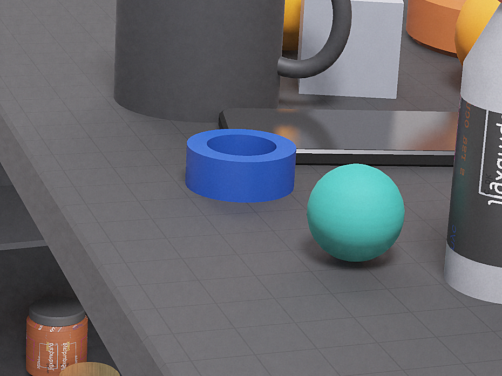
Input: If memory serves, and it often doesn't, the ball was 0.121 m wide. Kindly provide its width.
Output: 0.039 m
